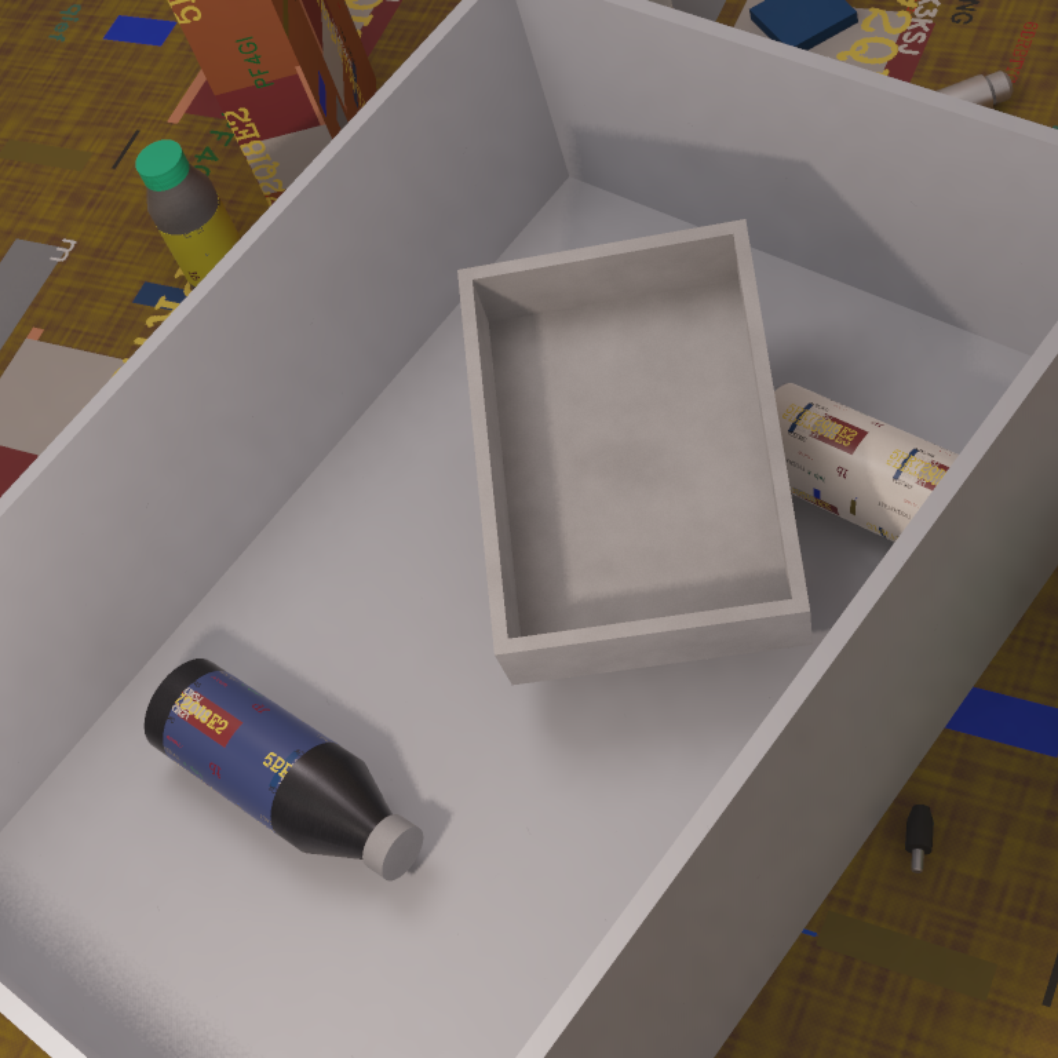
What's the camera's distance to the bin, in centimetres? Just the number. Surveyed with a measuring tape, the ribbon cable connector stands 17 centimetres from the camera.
97.6

